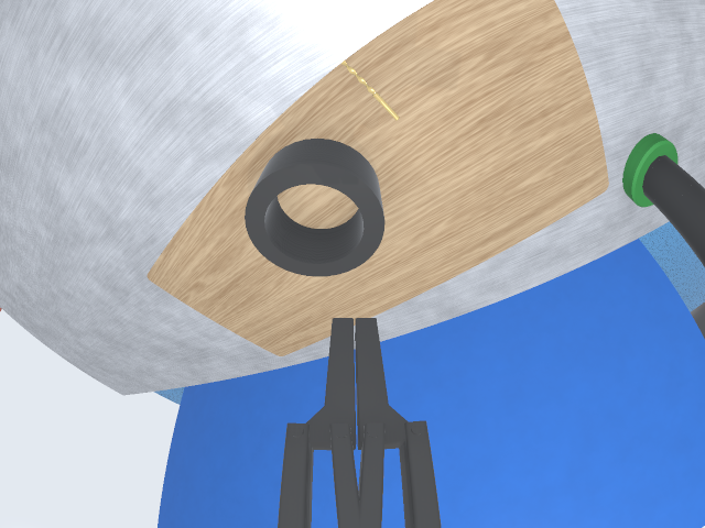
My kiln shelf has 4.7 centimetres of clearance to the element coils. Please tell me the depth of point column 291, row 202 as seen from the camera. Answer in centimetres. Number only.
26
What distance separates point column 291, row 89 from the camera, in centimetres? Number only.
19
